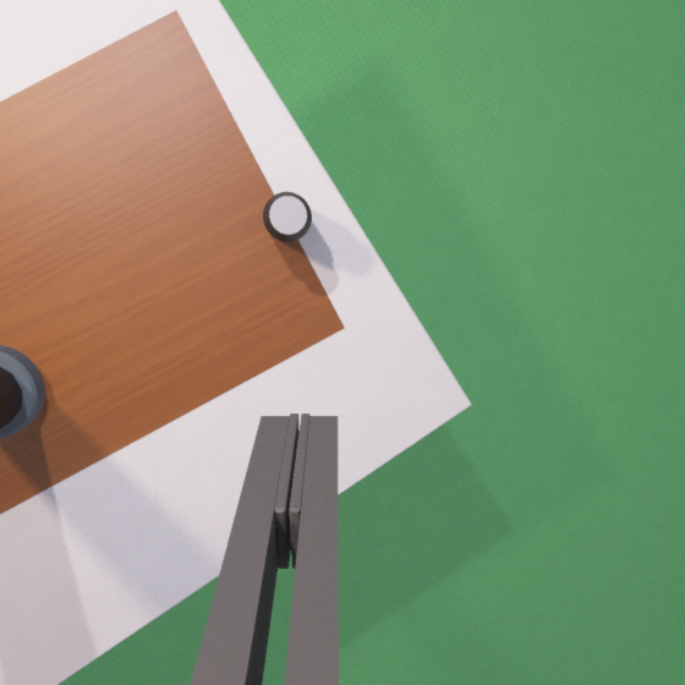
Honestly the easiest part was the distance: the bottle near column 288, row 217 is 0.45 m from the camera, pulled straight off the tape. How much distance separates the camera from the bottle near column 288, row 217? The depth is 0.45 m.
